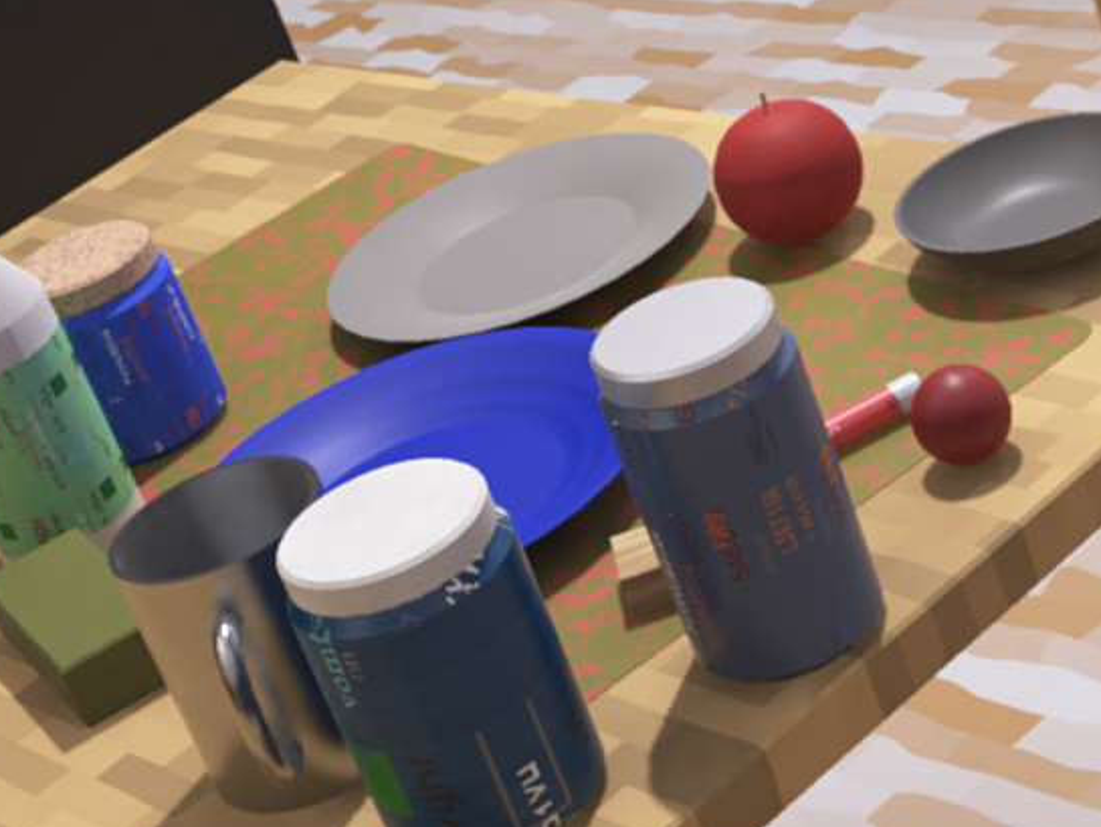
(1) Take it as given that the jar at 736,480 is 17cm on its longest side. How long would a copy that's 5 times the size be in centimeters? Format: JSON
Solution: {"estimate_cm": 85}
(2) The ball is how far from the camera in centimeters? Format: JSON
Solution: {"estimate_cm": 139}
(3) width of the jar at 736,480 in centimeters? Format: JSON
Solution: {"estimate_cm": 8}
